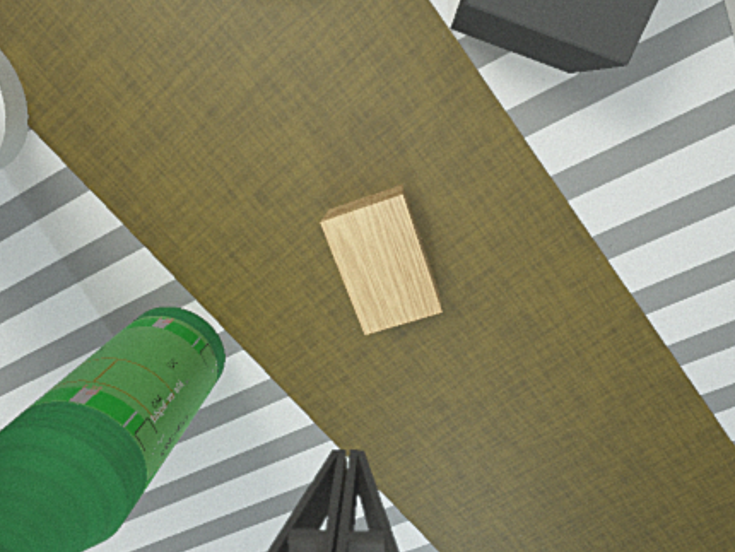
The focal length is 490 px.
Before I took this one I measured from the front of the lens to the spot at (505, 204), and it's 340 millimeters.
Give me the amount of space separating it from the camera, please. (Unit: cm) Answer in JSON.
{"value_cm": 34}
